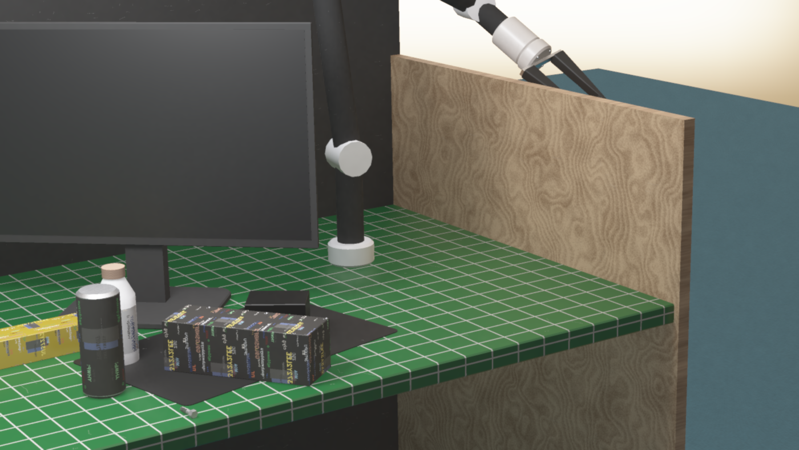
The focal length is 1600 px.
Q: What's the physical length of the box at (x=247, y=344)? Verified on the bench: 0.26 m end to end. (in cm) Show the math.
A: Physical size = 26.0 cm (as stated)
No estimate is needed, so the answer is 26.0 cm.
